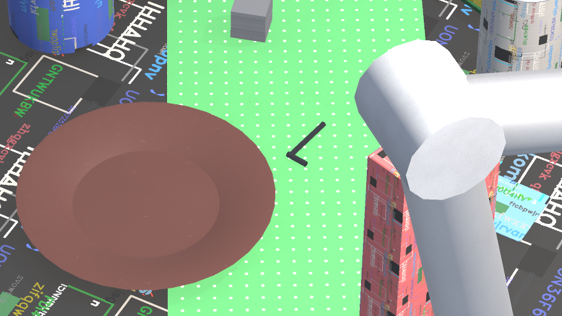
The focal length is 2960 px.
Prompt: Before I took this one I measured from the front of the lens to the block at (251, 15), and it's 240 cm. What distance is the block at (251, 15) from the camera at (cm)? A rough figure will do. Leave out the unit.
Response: 240

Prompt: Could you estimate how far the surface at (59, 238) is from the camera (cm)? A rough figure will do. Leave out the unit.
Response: 225

